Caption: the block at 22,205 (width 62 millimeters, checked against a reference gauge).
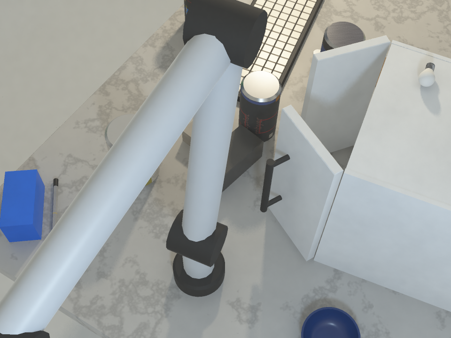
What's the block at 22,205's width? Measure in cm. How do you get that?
Real size ≈ 6.2 cm (your figure)
Answer: 6.2 cm
